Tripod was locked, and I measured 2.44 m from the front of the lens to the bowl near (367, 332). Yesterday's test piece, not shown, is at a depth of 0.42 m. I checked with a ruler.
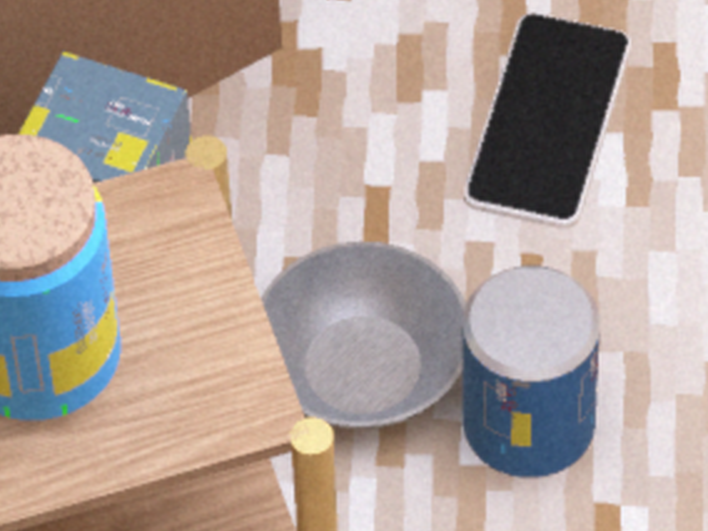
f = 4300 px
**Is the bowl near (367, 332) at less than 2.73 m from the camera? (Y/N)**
Y

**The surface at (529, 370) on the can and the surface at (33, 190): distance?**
0.43 m

